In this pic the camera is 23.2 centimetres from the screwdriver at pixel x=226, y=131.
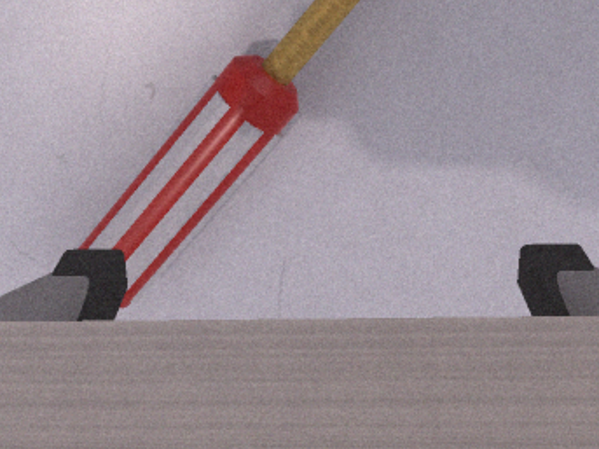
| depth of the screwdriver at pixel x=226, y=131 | 23.2 centimetres |
